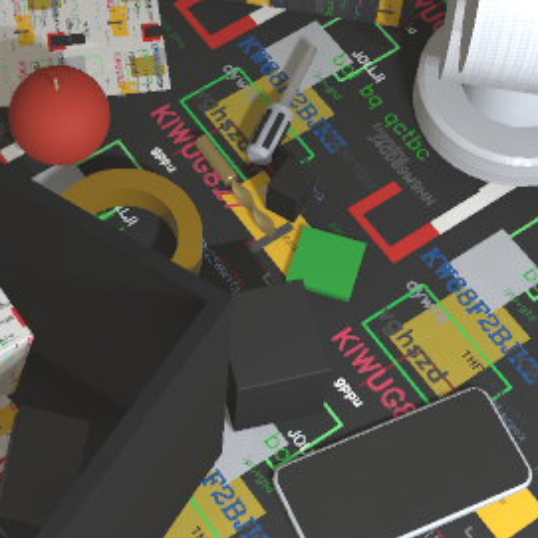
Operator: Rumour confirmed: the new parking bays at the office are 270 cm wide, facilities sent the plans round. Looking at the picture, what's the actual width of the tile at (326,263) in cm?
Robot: 4.5 cm
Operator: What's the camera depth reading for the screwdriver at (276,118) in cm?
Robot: 116.7 cm
